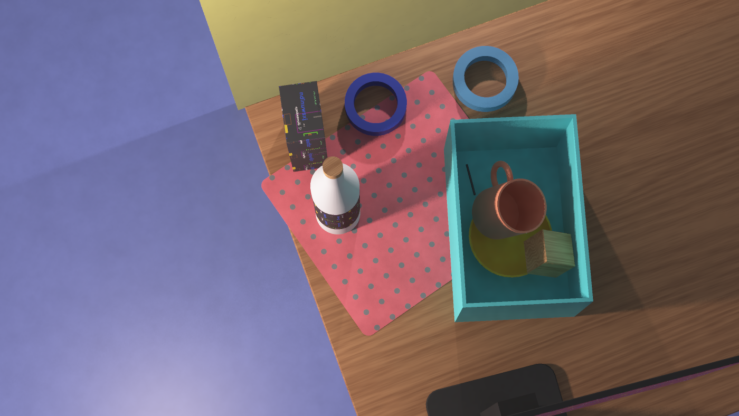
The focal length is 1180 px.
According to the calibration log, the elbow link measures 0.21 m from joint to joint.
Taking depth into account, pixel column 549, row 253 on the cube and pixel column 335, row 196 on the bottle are 0.36 m apart.
